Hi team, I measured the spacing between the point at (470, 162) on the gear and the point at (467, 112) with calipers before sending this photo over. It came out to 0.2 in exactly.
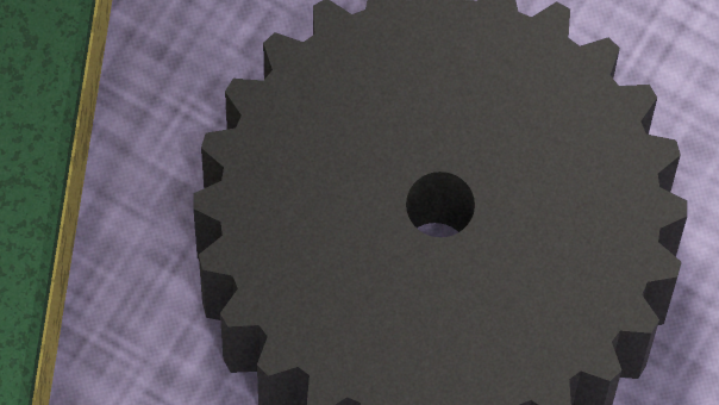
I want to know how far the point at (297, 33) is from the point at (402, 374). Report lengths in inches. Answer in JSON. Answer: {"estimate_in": 1.8}
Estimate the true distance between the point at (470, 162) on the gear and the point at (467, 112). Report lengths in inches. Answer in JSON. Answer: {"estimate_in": 0.2}
